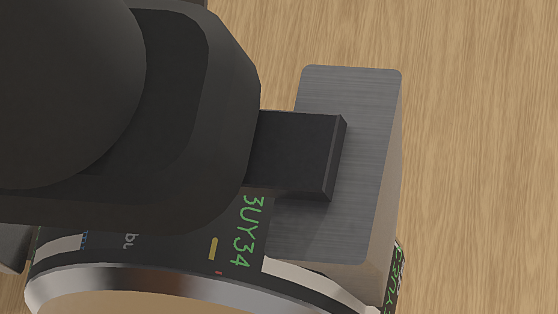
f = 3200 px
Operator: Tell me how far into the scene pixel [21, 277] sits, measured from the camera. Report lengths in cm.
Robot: 200.9 cm
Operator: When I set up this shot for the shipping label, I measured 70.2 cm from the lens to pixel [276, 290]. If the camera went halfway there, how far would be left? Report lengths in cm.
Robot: 35.1 cm
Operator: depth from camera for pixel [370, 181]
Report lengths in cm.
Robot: 65.1 cm
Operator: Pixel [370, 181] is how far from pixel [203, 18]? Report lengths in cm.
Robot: 4.8 cm
